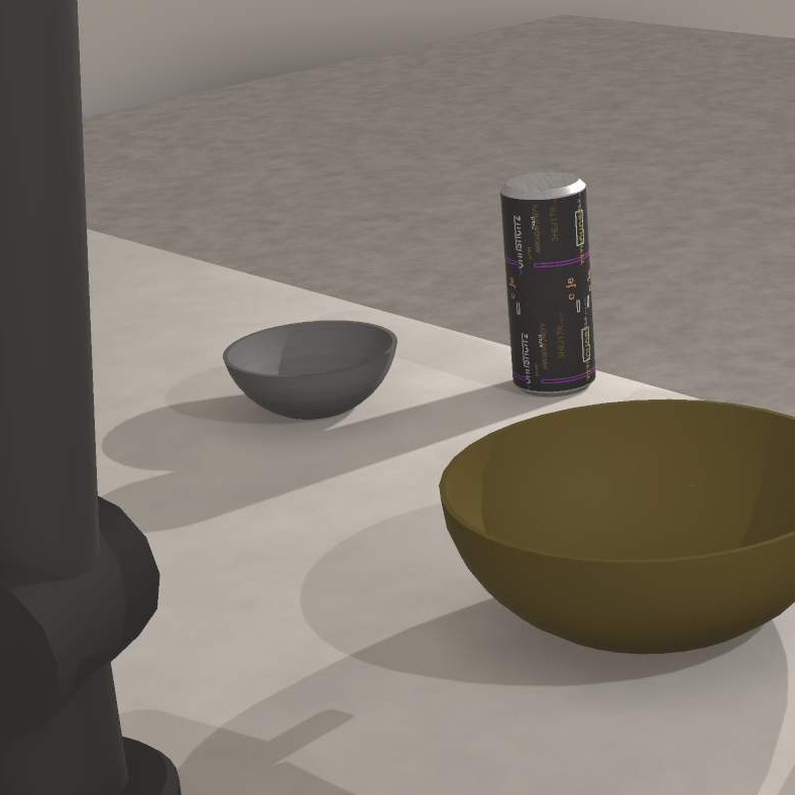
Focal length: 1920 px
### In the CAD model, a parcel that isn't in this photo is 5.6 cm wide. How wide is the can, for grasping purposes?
about 5.2 cm

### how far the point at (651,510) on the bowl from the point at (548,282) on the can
about 24.2 cm

